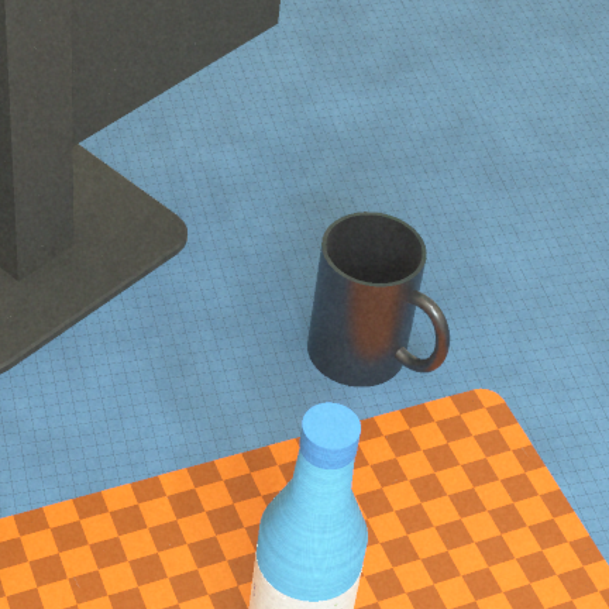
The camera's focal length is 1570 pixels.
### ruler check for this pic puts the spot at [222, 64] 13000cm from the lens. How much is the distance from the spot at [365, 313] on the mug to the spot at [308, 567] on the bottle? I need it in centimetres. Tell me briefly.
Looks like 26.4cm.

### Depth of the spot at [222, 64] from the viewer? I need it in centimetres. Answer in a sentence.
That 13000cm doesn't fit this picture. I'd estimate 136.2cm.

